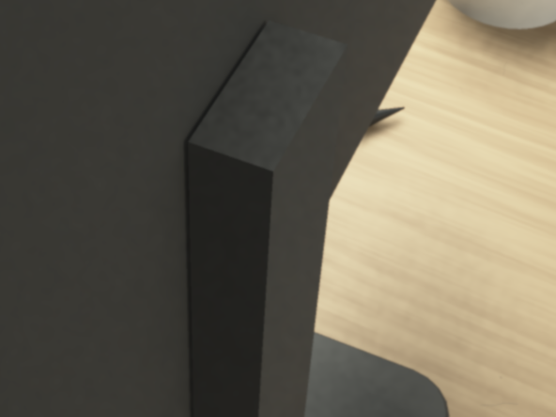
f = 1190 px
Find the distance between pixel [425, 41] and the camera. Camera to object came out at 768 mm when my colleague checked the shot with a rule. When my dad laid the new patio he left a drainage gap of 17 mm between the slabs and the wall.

768 mm

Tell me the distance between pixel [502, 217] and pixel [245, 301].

342 mm

